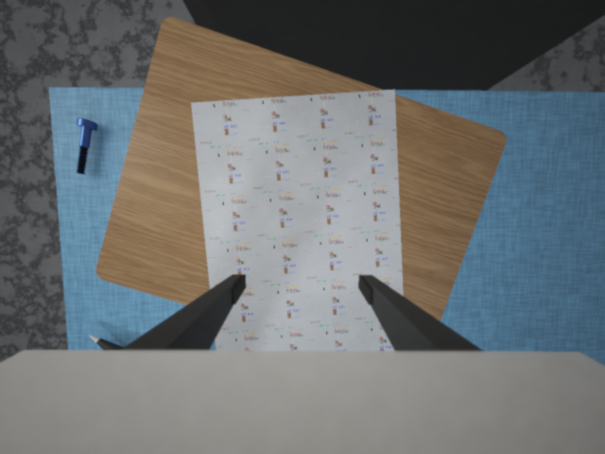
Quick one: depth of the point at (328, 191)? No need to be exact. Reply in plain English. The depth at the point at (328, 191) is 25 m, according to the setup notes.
Roughly 25 cm. The 25 m figure must have the wrong number or unit.
